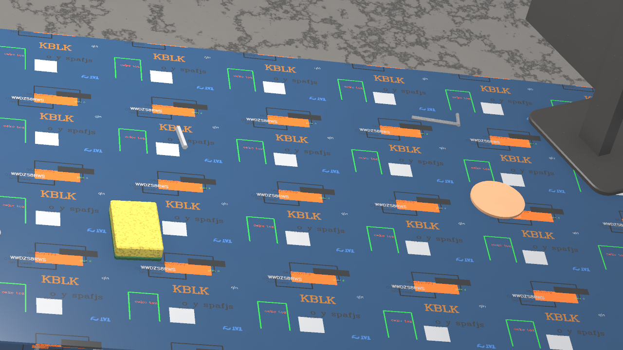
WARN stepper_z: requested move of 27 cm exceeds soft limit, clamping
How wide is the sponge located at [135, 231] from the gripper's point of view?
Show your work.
Distance from the camera ≈ 289.5 cm
Edge pixels: (111, 230), (160, 230)
Span in pixels = 160 − 111 = 49 px
Focal length ≈ 2030 px
Actual span = distance from the camera × span in pixels / focal length = 289.5 × 49 / 2030 = 7.0 cm
